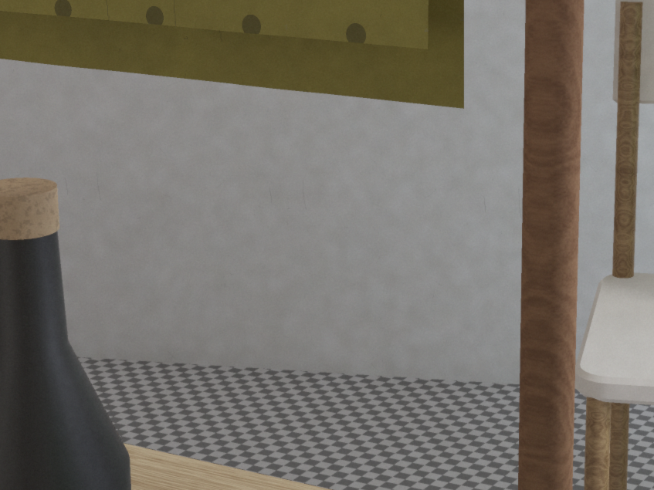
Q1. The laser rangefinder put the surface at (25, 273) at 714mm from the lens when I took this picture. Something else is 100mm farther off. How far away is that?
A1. That comes to 814mm.

